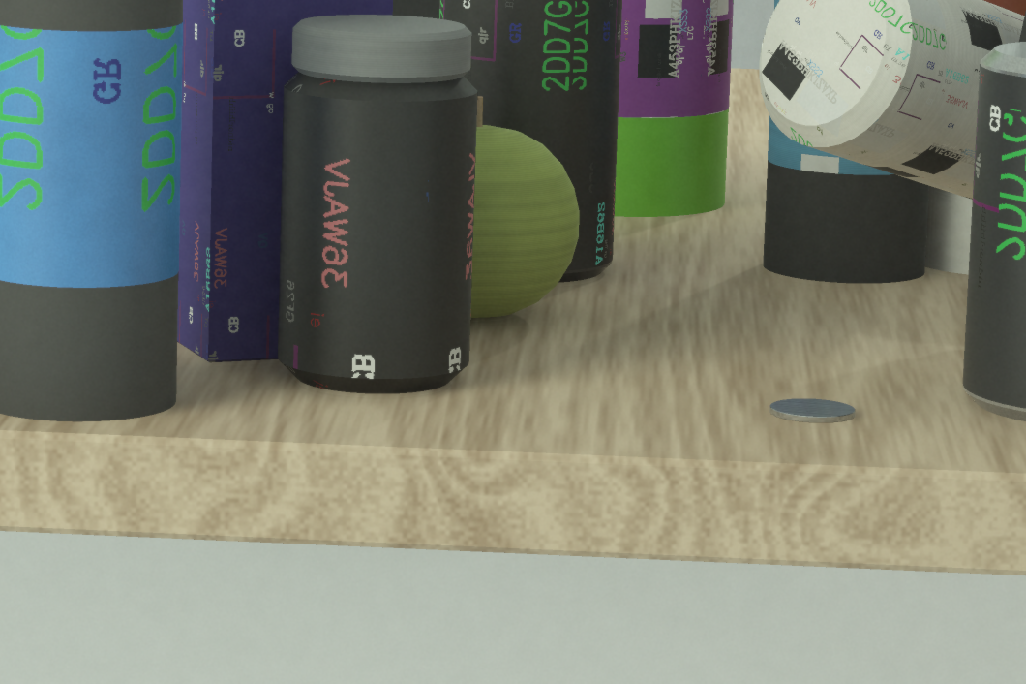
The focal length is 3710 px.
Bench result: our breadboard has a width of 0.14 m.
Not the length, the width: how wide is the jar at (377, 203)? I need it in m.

approximately 0.059 m

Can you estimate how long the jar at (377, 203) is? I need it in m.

approximately 0.117 m

